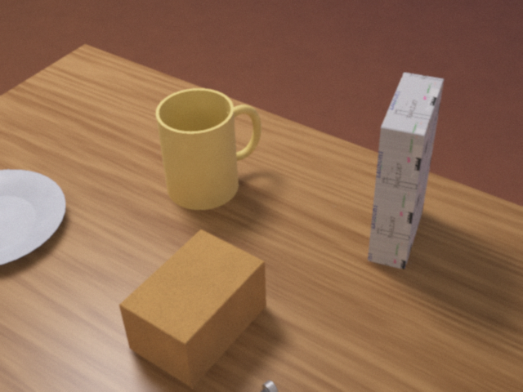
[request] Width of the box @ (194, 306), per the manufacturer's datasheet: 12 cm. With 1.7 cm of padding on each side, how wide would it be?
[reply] 15.4 cm.
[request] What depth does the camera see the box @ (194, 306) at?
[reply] 57.7 cm.
